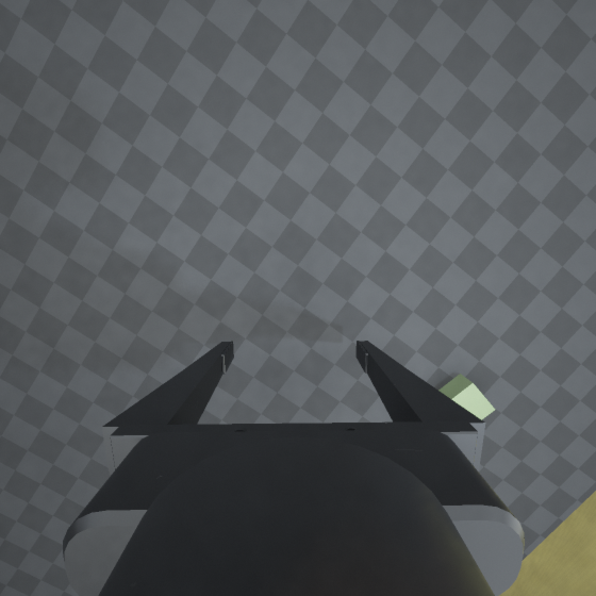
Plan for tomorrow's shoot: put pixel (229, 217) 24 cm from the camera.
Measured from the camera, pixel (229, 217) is 18.3 cm away.
